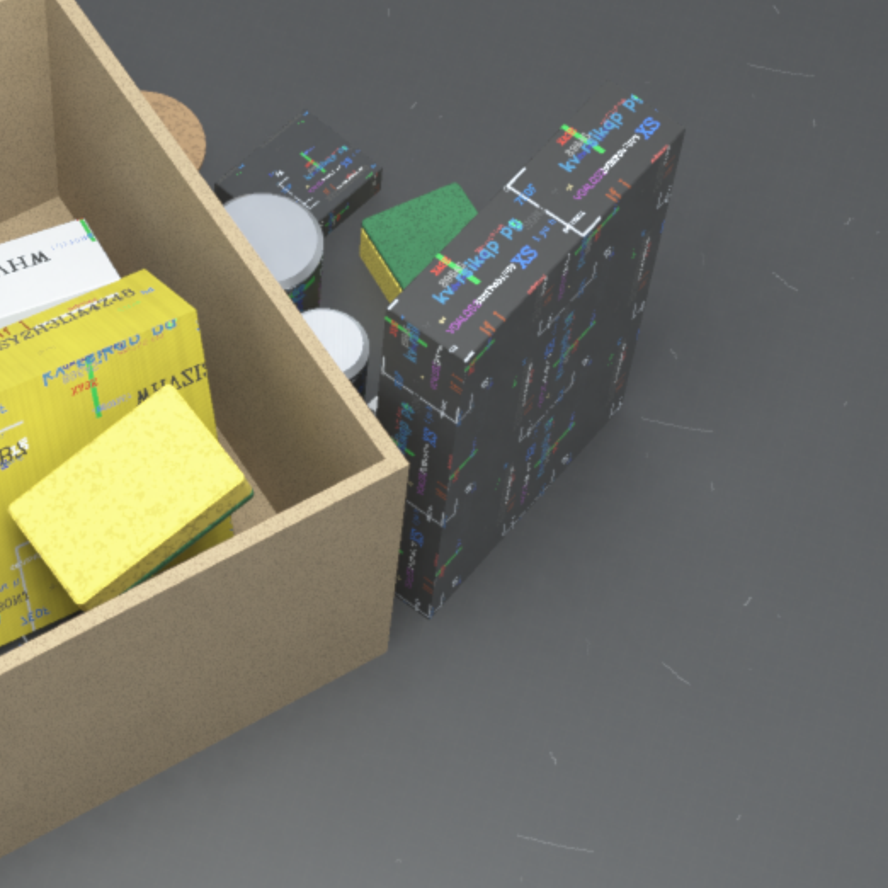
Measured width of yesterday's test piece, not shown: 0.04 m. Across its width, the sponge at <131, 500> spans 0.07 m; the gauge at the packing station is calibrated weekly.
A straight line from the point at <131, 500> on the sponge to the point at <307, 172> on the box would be 0.35 m long.
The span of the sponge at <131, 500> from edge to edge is 0.07 m.
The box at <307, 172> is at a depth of 1.72 m.
